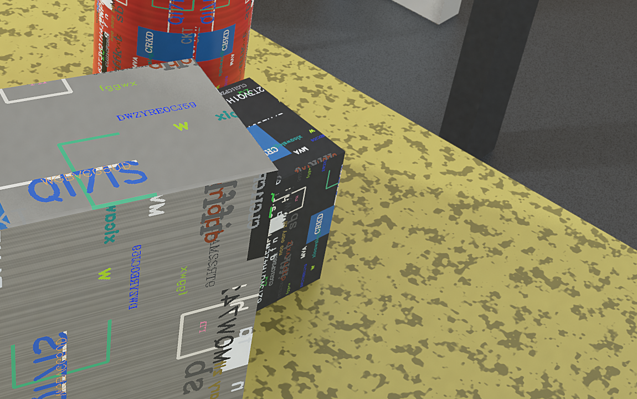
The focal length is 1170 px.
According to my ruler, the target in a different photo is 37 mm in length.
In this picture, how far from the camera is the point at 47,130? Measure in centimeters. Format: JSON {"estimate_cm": 33.6}
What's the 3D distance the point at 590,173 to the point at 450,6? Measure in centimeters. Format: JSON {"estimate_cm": 57.3}
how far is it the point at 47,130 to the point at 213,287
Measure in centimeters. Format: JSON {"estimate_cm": 6.9}
